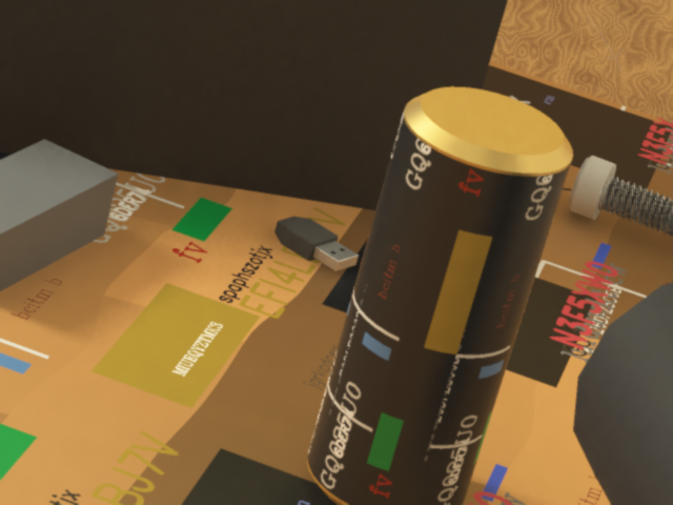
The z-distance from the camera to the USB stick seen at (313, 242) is 95.2 cm.
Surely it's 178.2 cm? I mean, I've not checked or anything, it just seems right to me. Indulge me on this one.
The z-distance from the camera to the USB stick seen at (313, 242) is 95.2 cm.
